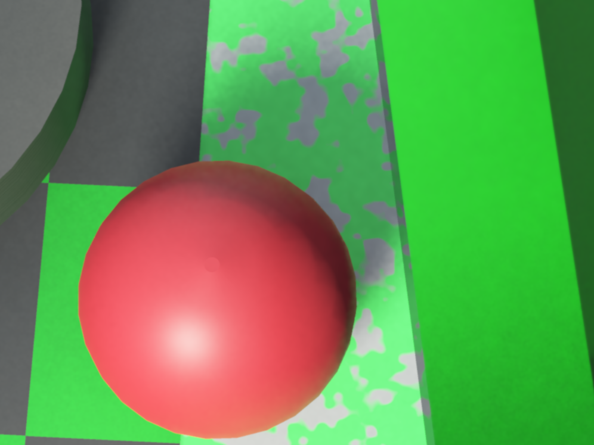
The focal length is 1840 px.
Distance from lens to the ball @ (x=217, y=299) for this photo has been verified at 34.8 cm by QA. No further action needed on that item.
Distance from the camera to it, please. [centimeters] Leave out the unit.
34.8
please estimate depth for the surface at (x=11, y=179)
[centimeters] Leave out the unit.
39.3
